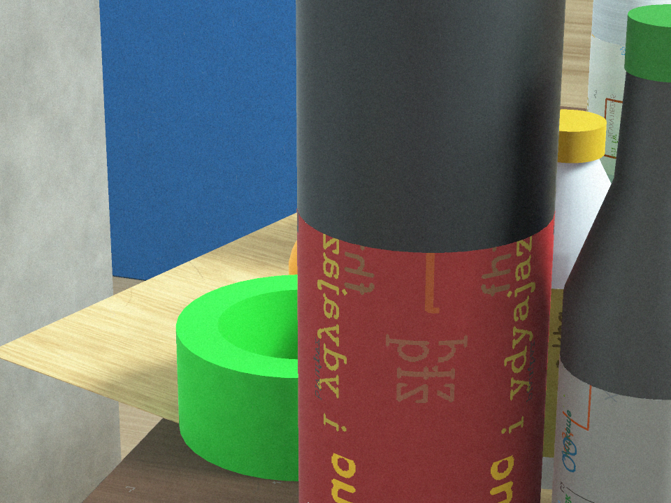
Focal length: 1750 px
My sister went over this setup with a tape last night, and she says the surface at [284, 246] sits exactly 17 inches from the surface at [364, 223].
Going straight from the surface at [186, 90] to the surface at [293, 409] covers 86.2 inches.
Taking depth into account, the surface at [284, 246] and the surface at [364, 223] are 17 inches apart.
